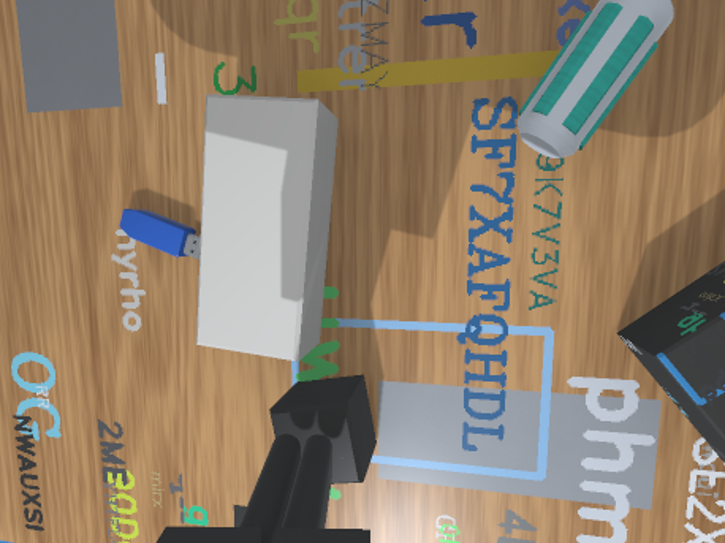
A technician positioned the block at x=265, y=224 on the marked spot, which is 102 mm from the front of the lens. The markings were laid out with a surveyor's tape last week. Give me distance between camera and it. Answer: The camera is 102 mm from the block at x=265, y=224.
